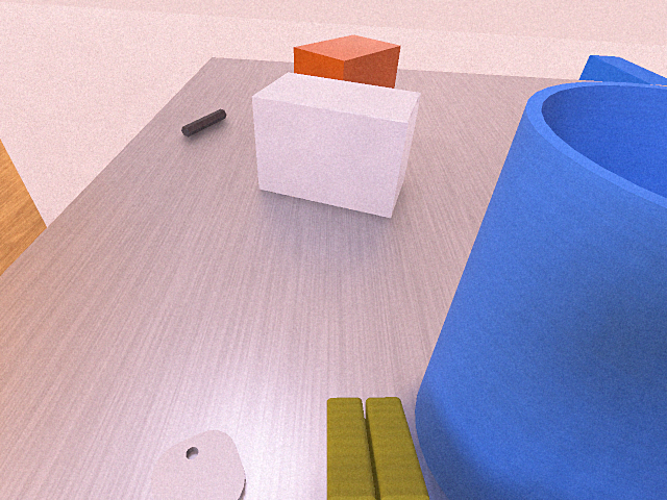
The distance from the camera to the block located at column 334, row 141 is 22 centimetres.
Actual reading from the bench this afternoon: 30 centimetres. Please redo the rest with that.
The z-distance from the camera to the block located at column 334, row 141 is 30 centimetres.
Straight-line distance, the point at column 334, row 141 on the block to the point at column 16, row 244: 90 centimetres.
